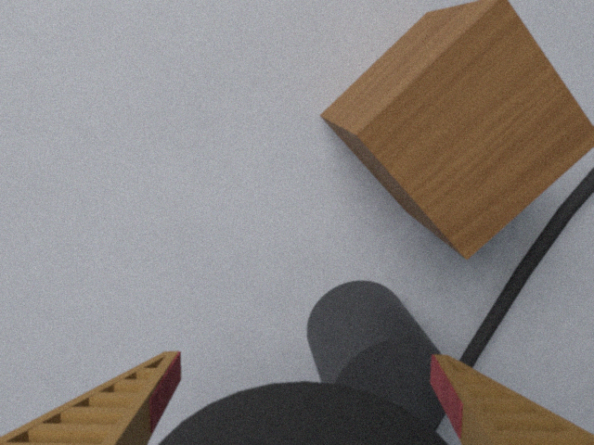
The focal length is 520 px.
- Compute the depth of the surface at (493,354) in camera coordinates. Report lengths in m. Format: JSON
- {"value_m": 0.243}
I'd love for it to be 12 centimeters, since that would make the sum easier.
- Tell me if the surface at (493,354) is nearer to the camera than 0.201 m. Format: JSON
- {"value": false}
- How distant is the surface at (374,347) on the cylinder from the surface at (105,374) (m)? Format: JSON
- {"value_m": 0.115}
